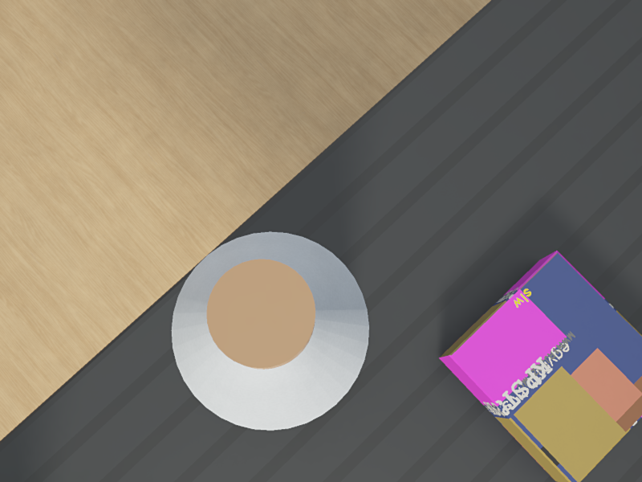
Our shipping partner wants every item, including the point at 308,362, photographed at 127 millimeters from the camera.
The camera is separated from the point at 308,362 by 224 millimeters.
